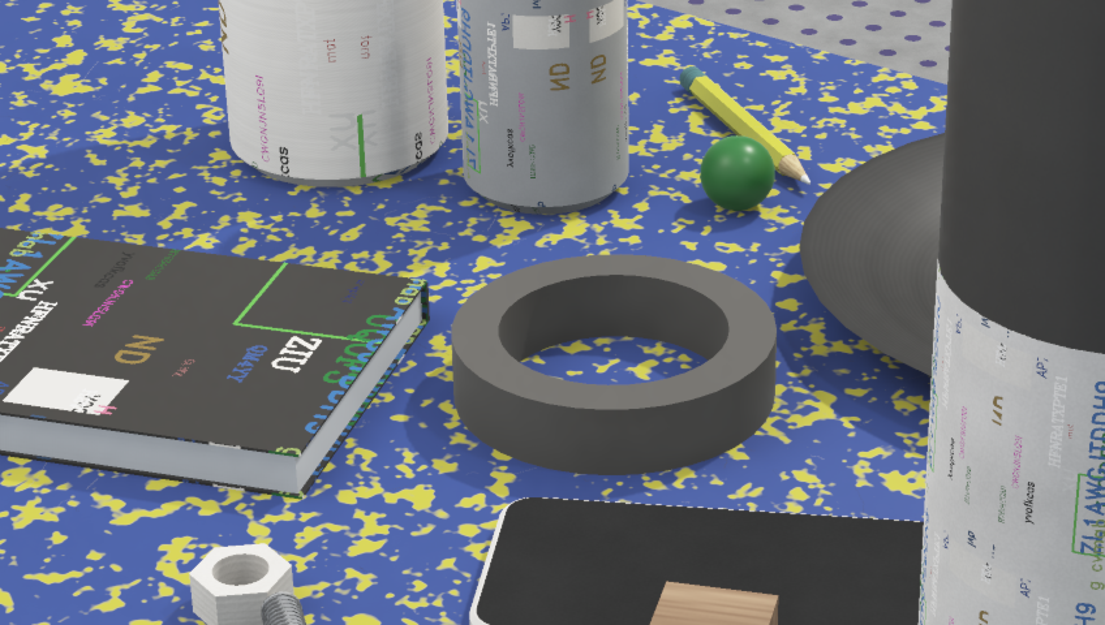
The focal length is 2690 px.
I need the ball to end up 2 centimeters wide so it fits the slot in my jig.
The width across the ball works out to 2.7 centimeters.
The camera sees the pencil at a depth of 106.6 centimeters.
